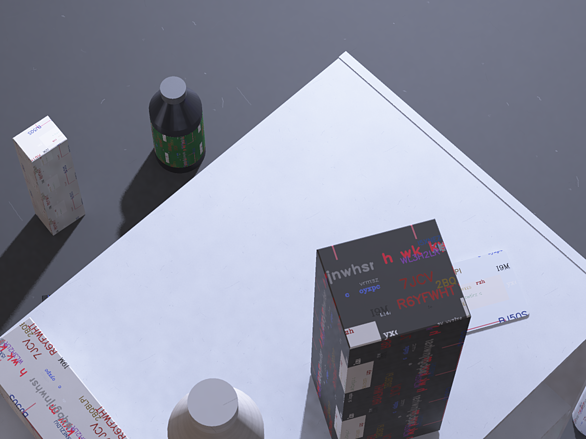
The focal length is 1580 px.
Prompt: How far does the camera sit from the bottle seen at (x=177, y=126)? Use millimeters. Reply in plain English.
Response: Close to 1844 mm.

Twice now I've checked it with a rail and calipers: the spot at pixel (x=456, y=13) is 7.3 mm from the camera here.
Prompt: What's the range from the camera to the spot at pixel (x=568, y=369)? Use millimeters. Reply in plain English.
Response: 1292 mm from the camera.

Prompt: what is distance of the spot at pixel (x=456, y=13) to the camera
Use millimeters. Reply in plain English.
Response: I think there's been a mix-up: it looks like 2048 mm, not 7.3 mm.

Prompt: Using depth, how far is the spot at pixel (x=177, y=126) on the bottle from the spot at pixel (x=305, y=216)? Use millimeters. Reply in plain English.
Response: That's roughly 695 mm.

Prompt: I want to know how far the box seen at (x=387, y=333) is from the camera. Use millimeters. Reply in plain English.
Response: Maybe 911 mm.

